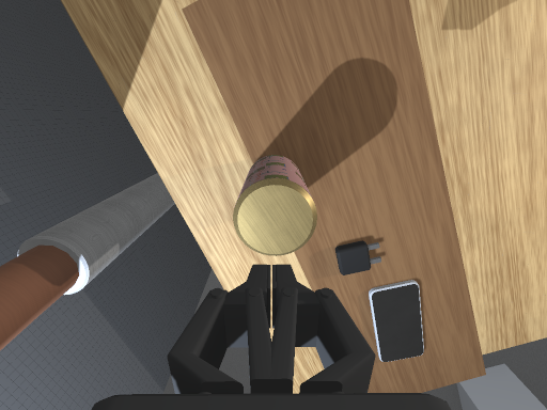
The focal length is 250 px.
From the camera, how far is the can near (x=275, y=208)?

7.5 inches

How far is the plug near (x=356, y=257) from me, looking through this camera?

12.8 inches

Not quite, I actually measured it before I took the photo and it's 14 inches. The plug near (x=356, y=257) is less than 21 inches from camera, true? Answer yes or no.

Yes

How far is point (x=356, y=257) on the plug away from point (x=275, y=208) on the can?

7.9 inches

